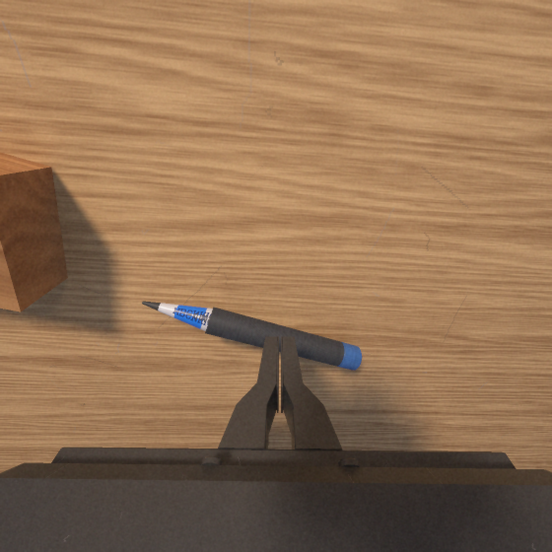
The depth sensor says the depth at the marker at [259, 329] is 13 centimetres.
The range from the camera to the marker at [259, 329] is 13 centimetres.
